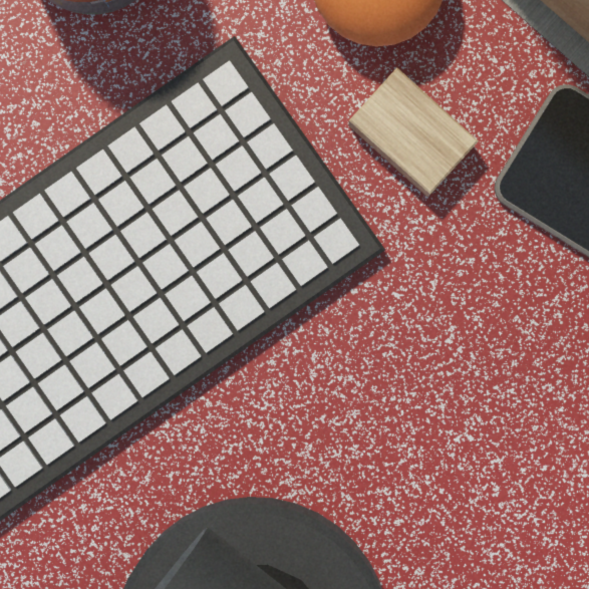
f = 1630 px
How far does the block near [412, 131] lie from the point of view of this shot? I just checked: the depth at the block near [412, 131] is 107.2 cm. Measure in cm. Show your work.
Distance ≈ 107.2 cm (from the question)
There's nothing to calculate: the depth is 107.2 cm.
